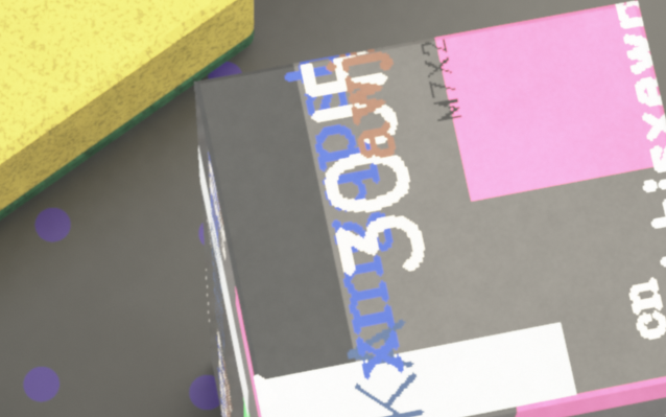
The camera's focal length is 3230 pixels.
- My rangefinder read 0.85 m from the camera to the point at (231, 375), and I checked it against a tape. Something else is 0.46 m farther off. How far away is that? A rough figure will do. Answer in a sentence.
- It works out to 1.31 m.
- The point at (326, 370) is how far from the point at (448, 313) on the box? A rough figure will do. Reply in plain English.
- Straight-line distance, the point at (448, 313) on the box to the point at (326, 370): 0.03 m.
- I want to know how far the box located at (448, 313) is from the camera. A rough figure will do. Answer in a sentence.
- Seen from the camera, the box located at (448, 313) lies at a depth of 0.72 m.
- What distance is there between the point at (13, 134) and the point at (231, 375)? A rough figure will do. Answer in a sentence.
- Going straight from the point at (13, 134) to the point at (231, 375) covers 0.14 m.
